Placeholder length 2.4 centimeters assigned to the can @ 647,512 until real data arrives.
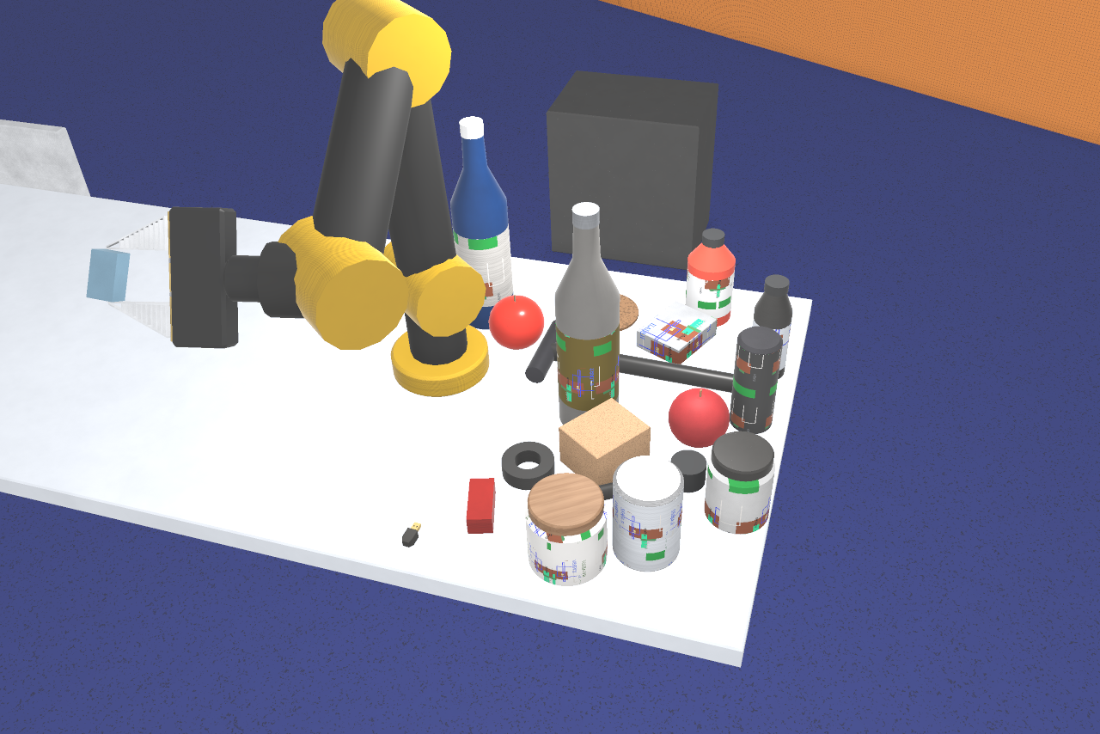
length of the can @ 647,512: 12.5 centimeters.
